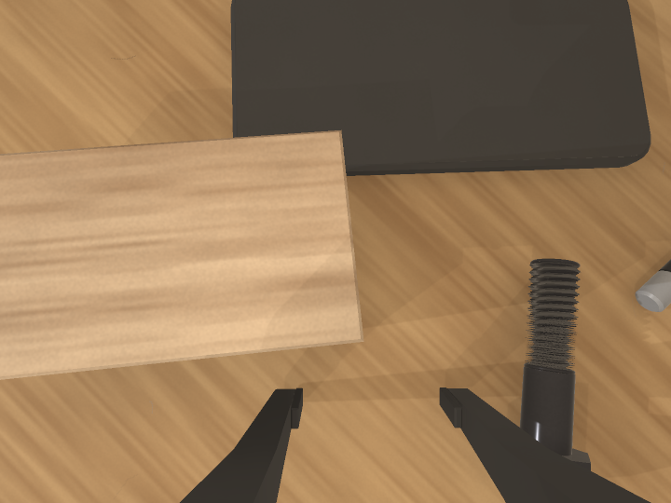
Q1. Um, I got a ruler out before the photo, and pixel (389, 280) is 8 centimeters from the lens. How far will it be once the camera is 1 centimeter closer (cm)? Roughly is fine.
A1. 7 centimeters

